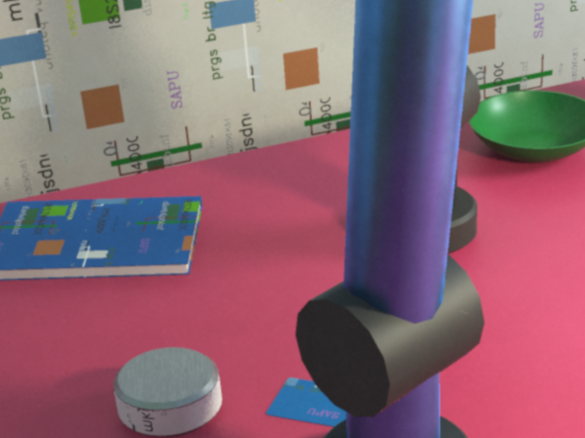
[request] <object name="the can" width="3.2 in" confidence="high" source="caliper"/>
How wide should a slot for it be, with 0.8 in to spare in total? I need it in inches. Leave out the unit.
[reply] 4
